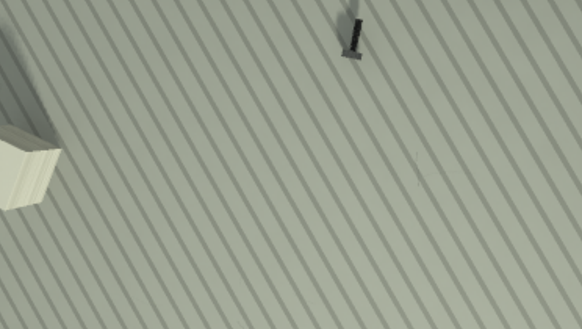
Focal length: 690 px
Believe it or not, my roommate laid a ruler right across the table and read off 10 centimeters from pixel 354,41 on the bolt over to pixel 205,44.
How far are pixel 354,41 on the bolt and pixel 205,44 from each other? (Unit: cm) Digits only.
10
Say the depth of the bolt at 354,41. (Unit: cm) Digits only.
42.9
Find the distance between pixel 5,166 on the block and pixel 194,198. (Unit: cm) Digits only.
12
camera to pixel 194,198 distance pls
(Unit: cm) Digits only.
46.9
